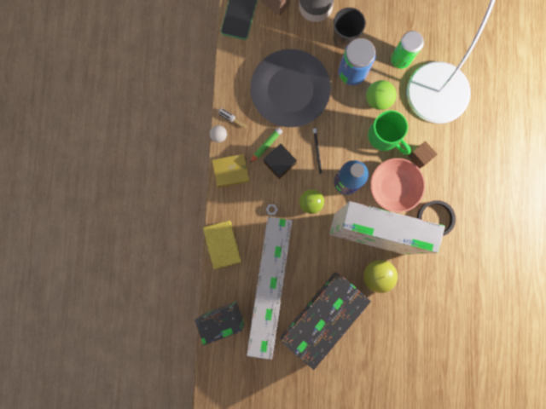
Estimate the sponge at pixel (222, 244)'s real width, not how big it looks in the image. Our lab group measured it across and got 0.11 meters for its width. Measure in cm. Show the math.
Physical span ≈ 11.0 cm (your figure)
There's nothing to calculate: the width is 11.0 cm.
